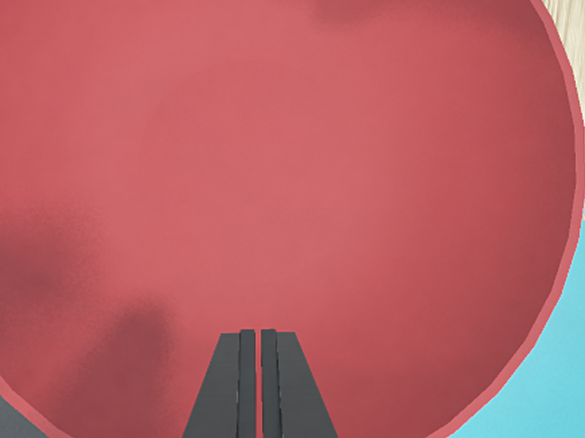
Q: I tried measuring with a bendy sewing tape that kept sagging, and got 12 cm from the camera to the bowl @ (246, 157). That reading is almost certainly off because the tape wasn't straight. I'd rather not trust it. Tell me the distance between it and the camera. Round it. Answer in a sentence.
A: It's about 22 cm away.
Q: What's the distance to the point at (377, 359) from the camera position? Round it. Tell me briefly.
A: Maybe 21 cm.
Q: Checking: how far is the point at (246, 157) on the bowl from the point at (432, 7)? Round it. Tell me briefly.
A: approx 8 cm
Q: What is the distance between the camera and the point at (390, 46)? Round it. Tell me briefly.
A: Depth: 22 cm.
